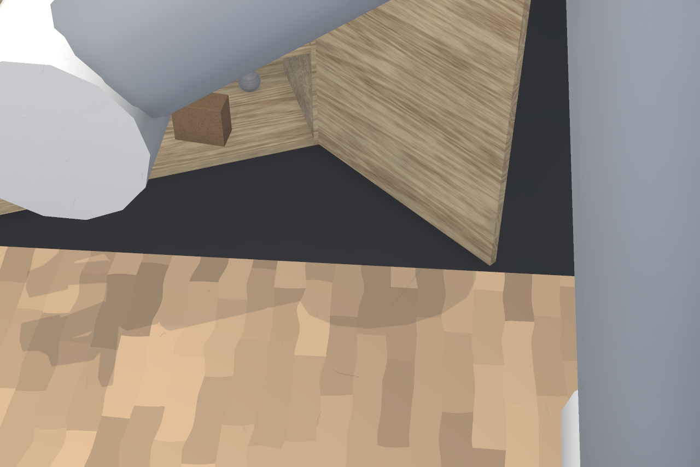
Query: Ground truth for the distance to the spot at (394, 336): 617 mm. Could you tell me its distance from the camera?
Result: 617 mm
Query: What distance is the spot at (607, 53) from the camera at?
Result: 262 mm
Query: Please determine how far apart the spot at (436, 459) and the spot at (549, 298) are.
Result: 126 mm
